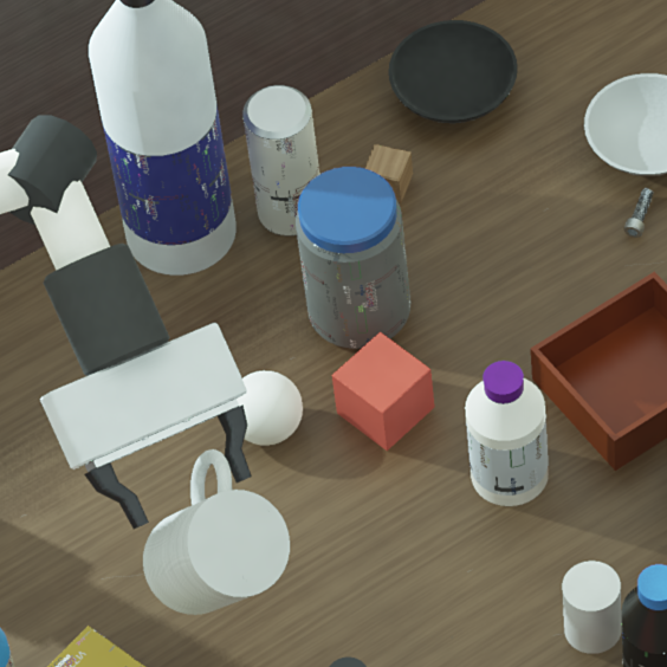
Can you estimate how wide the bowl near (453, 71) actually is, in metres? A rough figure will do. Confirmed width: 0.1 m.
0.1 m
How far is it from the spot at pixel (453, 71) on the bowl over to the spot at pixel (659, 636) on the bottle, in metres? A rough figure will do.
0.6 m
